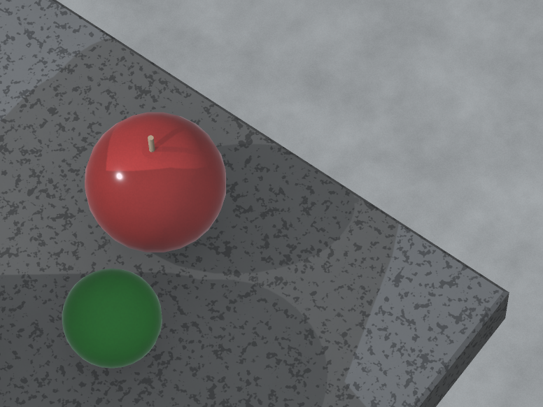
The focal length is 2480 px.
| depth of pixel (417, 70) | 78.6 inches. |
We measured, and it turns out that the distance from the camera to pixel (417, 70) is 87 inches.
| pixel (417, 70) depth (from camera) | 87 inches. |
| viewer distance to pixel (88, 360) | 46.2 inches. |
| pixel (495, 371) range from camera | 81.4 inches. |
